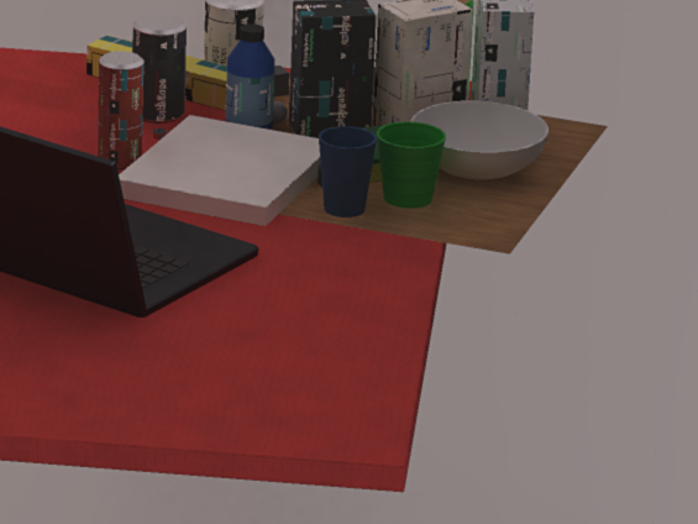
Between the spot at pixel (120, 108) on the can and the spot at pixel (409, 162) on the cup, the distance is 1.2 feet.
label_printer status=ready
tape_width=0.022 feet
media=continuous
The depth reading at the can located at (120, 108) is 14.9 feet.
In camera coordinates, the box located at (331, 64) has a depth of 15.3 feet.
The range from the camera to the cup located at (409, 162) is 14.7 feet.
